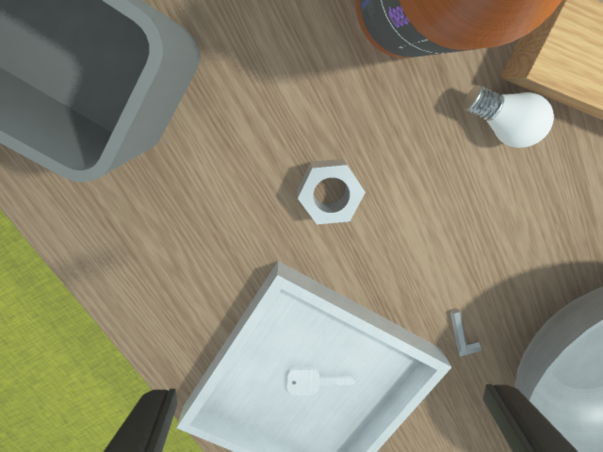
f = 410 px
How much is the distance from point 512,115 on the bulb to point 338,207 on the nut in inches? about 4.7 inches
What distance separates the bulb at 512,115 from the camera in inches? about 9.7 inches
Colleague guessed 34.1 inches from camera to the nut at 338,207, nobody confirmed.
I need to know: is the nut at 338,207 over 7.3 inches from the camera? yes
